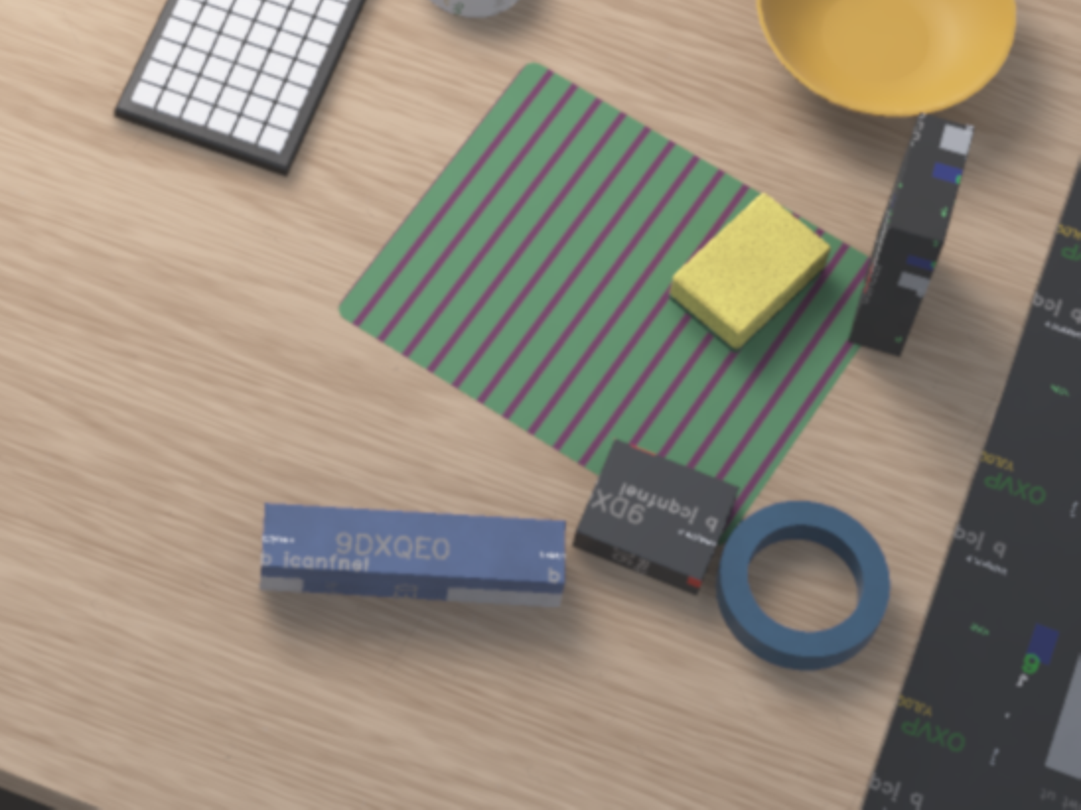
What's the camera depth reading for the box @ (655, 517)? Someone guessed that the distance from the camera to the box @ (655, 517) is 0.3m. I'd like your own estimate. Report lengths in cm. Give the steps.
True size ≈ 8.7 cm
Opposite edges: (593, 491), (717, 541)
Size in pixels = sqrt((717 - 593)^2 + (541 - 491)^2) = 134 px
Focal length ≈ 3700 px
Distance from the camera = focal length * true size / size in pixels = 3700 * 8.7 / 134 = 240.2 cm
